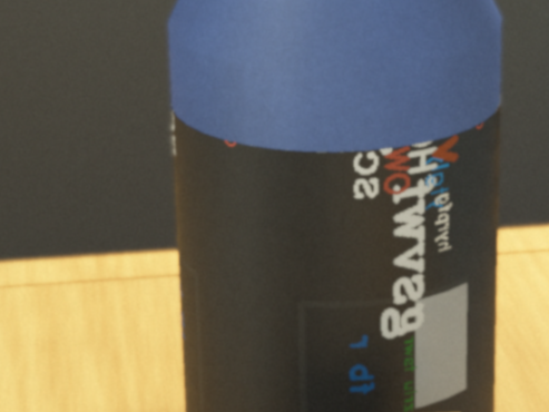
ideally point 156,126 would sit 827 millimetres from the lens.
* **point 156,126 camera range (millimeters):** 690
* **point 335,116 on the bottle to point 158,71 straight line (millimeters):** 431
